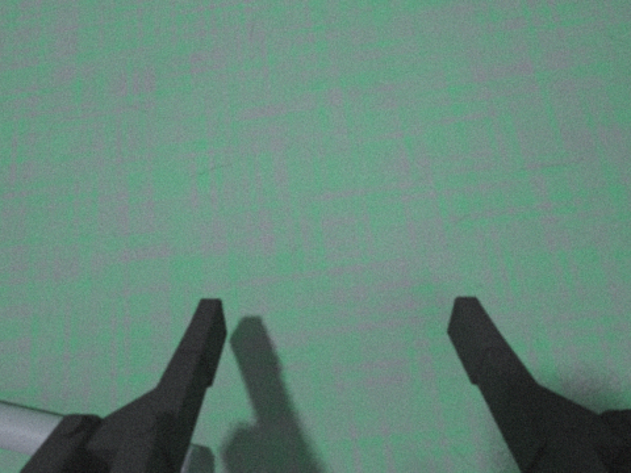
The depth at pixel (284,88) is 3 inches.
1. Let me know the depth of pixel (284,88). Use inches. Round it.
Using the given value, 3 inches.
